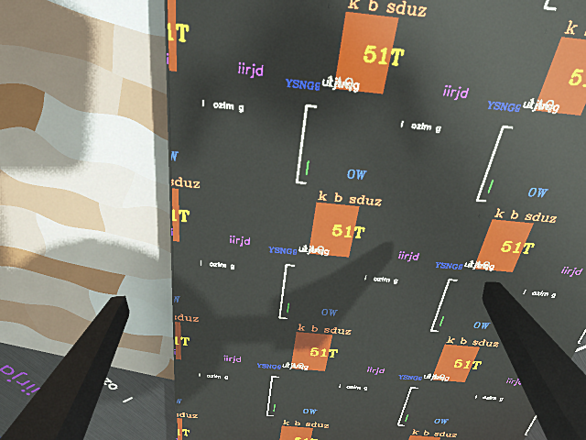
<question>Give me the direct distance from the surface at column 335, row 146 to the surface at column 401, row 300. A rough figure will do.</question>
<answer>About 0.06 m.</answer>
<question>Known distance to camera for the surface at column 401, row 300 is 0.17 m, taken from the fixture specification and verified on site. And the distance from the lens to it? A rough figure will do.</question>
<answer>0.17 m.</answer>
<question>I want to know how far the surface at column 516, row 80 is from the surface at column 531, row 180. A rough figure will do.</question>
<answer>About 0.03 m.</answer>
